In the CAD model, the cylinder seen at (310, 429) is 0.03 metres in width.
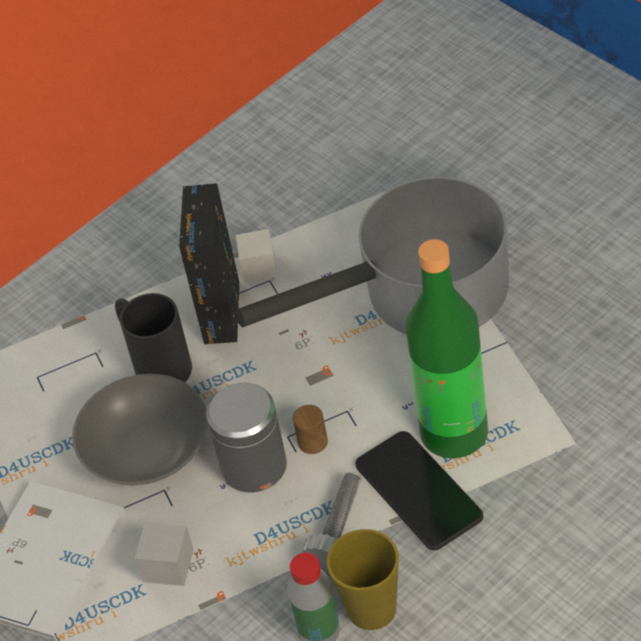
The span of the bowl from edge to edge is 0.14 metres.
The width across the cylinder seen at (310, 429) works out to 0.03 metres.
